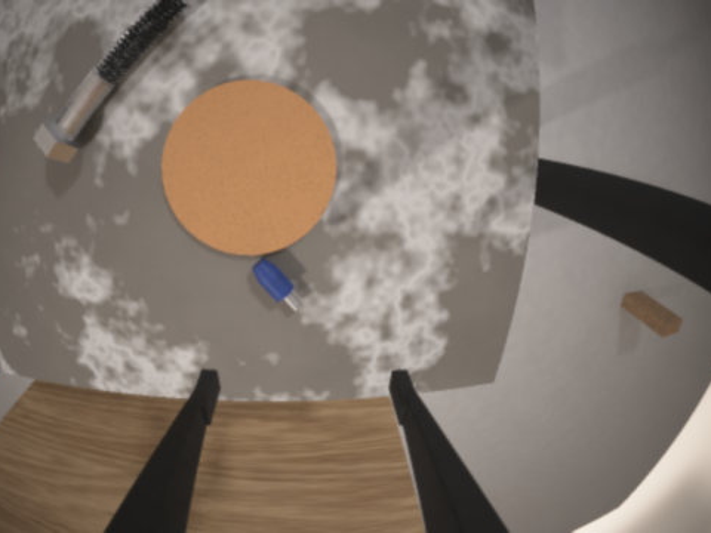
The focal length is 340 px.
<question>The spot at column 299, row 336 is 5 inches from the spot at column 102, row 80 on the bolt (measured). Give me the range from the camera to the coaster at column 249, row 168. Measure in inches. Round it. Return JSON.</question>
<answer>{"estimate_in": 4}</answer>
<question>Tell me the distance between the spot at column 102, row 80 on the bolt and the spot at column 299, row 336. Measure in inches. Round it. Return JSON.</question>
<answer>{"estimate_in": 5}</answer>
